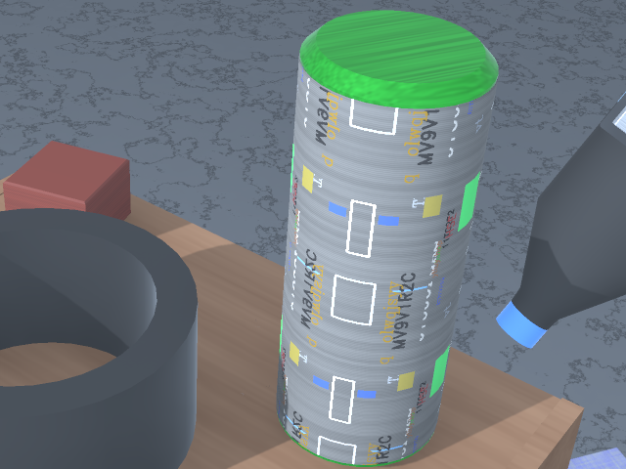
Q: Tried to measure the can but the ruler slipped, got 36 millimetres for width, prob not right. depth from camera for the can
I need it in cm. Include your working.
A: Actual span: about 5.1 cm
Edge pixels: (288, 222), (466, 254)
Span in pixels = sqrt((466 - 288)^2 + (254 - 222)^2) = 181 px
Focal length: about 1140 px
Depth = focal length * actual span / span in pixels = 1140 * 5.1 / 181 = 32.1 cm
